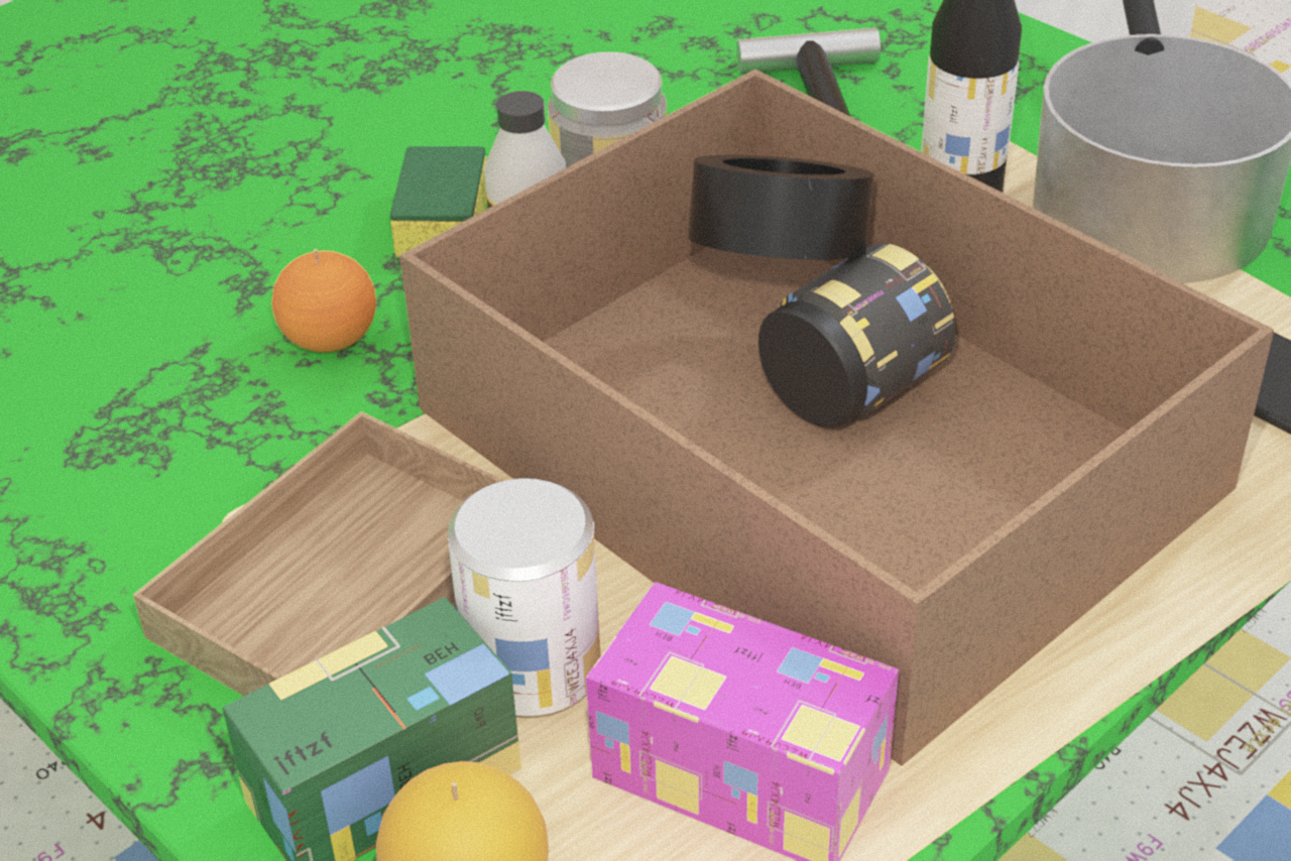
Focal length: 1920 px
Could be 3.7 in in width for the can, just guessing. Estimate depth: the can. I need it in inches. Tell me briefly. Somewhere near 37.5 in.
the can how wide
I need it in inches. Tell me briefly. Just about 2.8 in.
